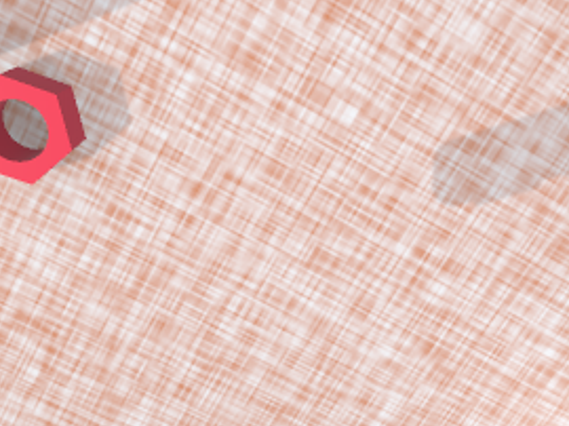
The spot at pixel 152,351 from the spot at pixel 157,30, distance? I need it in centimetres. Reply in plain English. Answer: The direct distance between the spot at pixel 152,351 and the spot at pixel 157,30 works out to 9.6 cm.
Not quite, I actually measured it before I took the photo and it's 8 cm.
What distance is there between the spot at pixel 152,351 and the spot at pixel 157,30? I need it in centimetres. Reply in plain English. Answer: Measured in 3D, the distance from the spot at pixel 152,351 to the spot at pixel 157,30 is 8 cm.
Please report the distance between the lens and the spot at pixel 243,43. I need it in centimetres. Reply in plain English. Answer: The camera is separated from the spot at pixel 243,43 by 18.1 cm.
